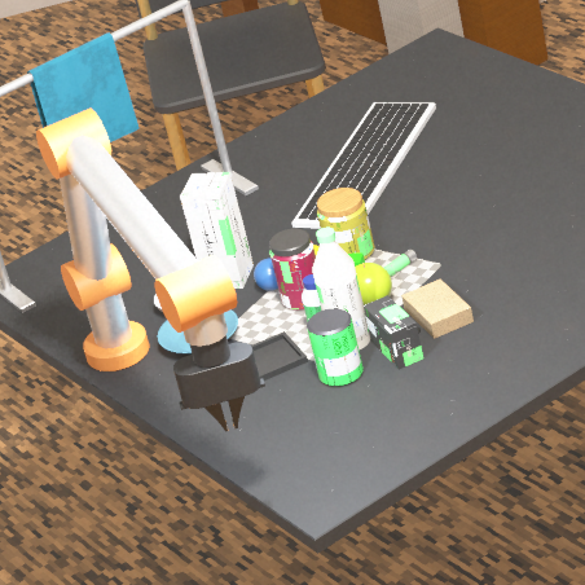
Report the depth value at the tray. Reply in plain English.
That's 3.8 metres.
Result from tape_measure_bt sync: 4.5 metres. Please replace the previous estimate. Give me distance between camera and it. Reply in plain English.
It's 4.5 metres away.
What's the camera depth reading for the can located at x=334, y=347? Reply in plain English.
4.31 metres.
